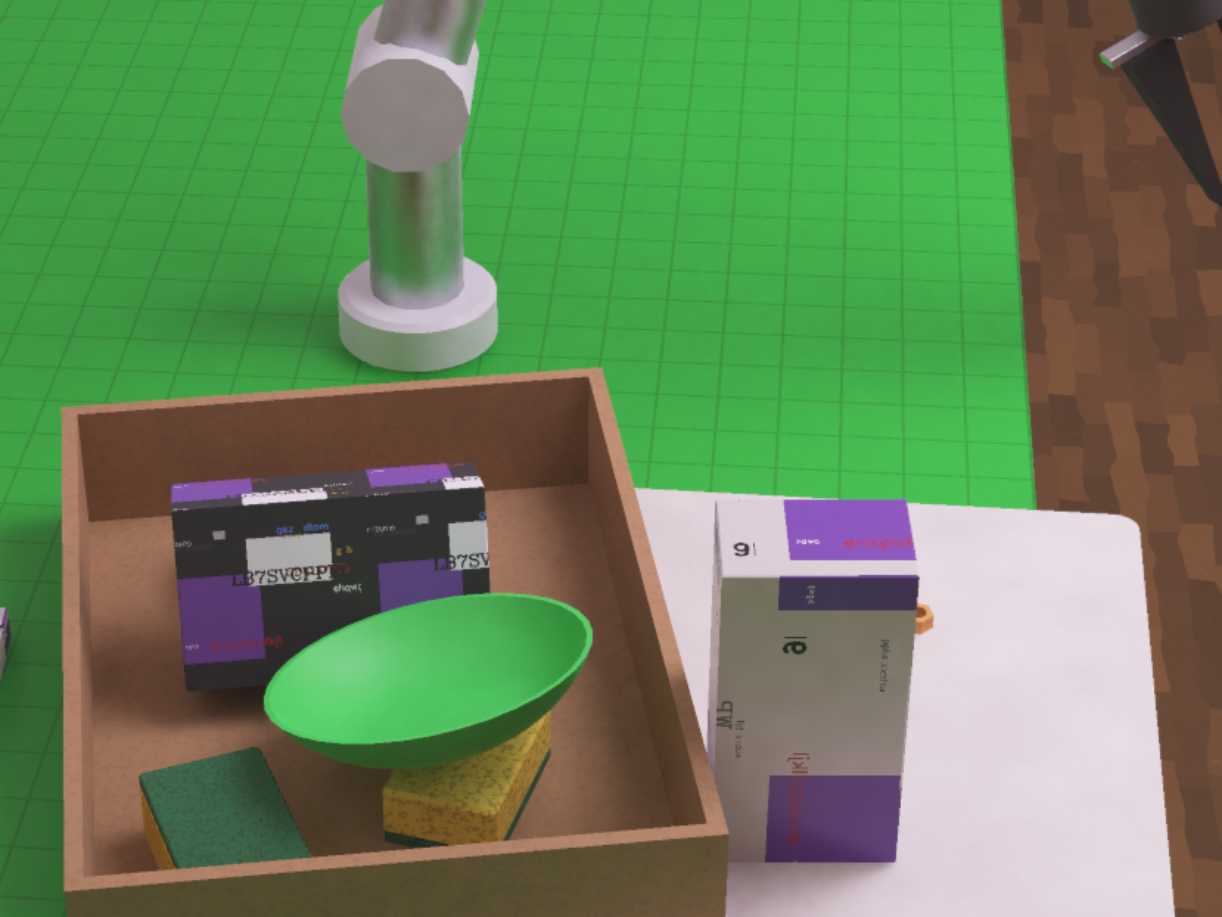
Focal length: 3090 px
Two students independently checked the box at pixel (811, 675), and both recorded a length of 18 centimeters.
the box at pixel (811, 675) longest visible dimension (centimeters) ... 18
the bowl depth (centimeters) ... 154
